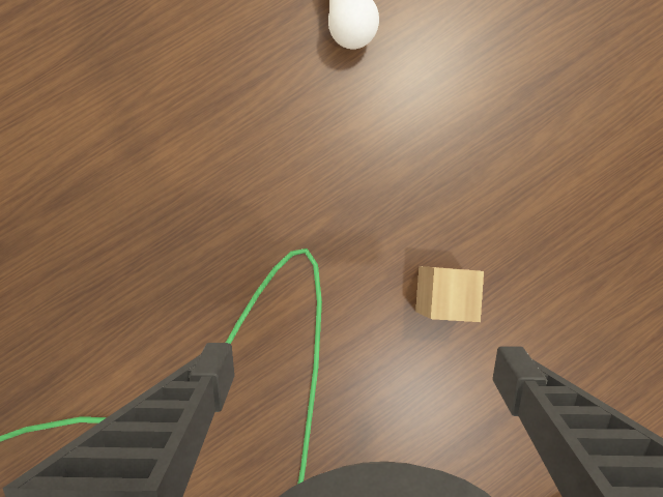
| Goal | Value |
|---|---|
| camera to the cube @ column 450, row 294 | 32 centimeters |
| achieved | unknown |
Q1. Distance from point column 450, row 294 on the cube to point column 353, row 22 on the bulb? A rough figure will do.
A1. 17 centimeters or so.

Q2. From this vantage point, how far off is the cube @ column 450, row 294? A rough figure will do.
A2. The cube @ column 450, row 294 sits about 24 centimeters away.

